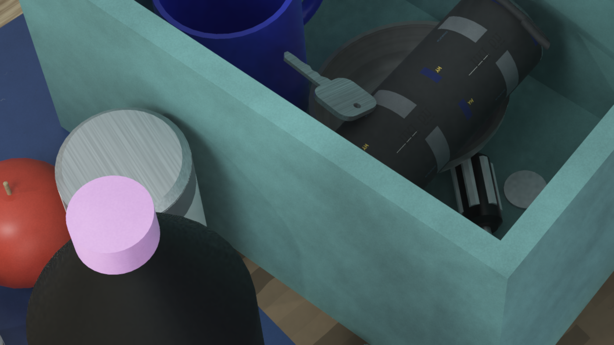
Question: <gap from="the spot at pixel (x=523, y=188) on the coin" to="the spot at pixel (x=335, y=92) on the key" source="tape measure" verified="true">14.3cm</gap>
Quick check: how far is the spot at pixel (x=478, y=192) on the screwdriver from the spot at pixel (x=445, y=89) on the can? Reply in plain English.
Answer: 7.7cm

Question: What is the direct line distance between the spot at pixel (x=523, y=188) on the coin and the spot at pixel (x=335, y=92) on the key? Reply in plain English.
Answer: Straight line: 14.3cm.

